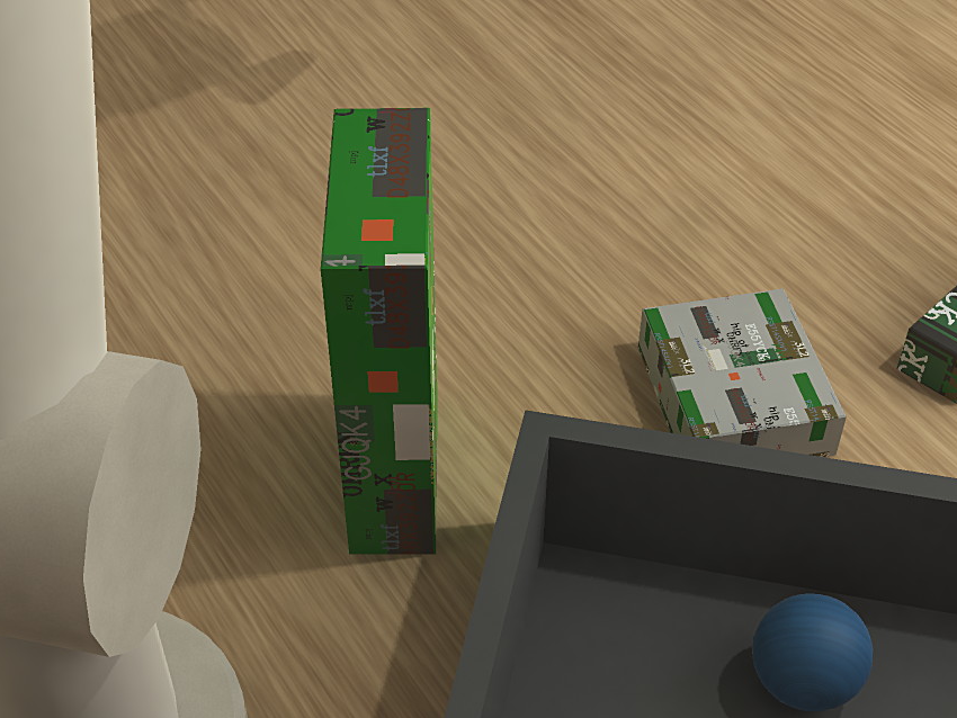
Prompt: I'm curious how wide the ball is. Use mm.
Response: 46 mm

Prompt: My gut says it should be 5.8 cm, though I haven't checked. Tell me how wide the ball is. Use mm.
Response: 46 mm

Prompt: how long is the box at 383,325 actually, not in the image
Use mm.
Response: 196 mm

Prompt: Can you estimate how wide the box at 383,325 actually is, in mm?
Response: 41 mm

